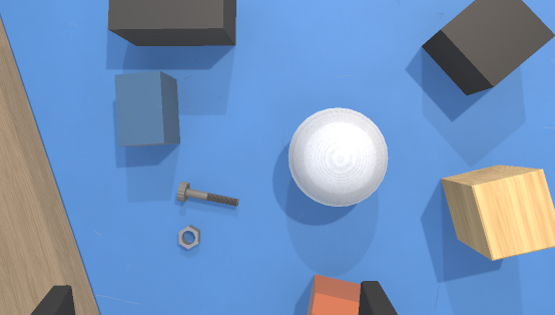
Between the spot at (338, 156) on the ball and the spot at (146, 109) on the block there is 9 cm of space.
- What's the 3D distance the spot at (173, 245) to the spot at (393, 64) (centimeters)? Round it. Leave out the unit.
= 14
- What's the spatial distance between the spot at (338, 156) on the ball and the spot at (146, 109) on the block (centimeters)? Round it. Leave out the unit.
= 9
